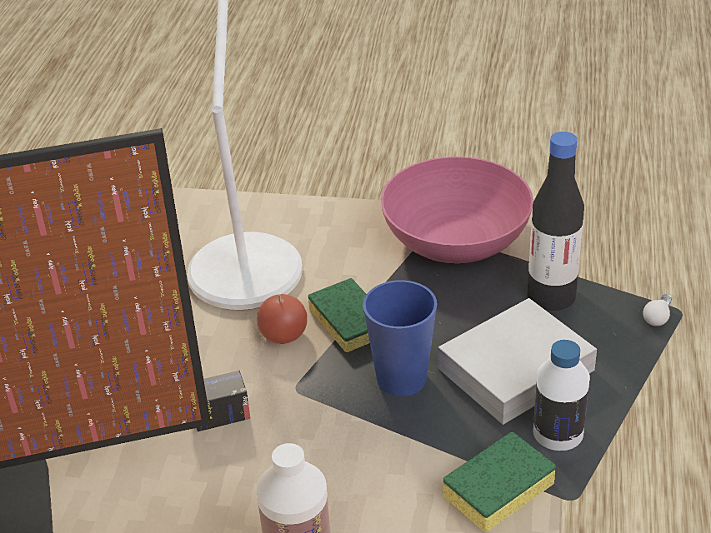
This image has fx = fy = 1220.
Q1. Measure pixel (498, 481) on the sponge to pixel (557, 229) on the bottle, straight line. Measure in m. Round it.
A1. 0.3 m

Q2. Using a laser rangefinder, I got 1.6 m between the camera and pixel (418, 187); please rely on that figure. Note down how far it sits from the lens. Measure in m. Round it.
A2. 1.6 m

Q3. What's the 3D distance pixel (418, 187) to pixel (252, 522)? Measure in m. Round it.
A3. 0.6 m

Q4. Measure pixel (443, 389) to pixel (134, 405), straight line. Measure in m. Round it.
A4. 0.4 m

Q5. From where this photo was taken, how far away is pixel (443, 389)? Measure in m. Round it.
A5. 1.4 m

